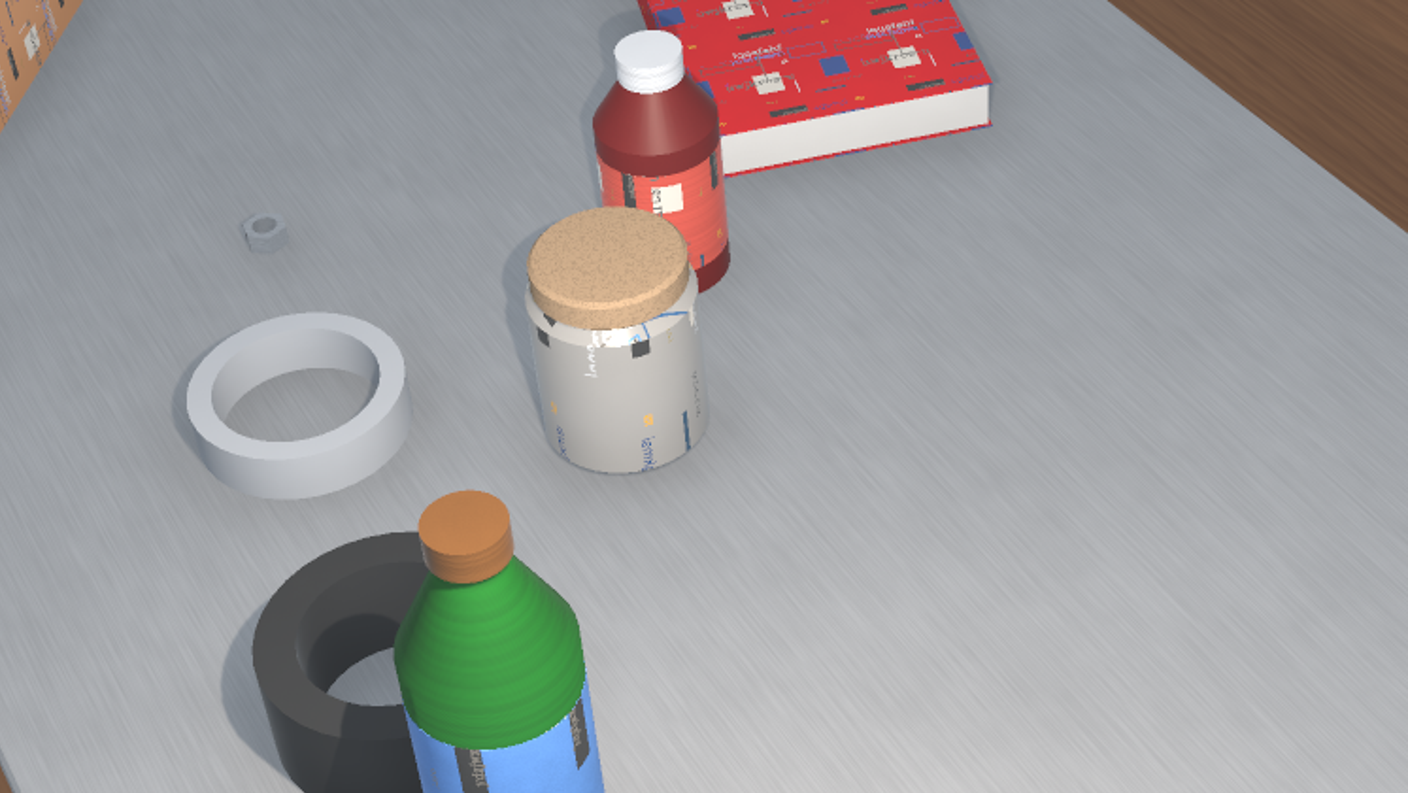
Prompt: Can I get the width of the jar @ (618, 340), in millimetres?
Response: About 71 millimetres

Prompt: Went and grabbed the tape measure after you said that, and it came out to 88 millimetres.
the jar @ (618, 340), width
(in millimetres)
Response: 88 millimetres

